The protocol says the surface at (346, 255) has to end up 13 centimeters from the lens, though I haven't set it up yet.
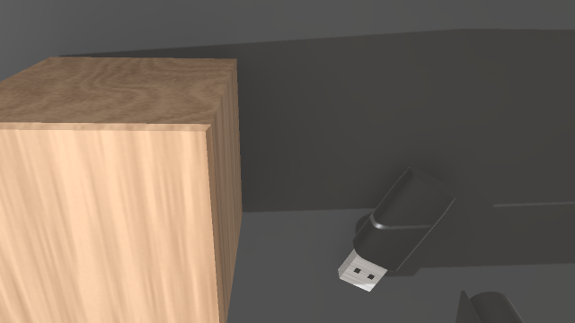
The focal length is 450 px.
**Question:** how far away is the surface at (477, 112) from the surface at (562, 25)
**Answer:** approx. 3 centimeters

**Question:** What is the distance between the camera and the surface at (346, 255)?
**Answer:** approx. 15 centimeters

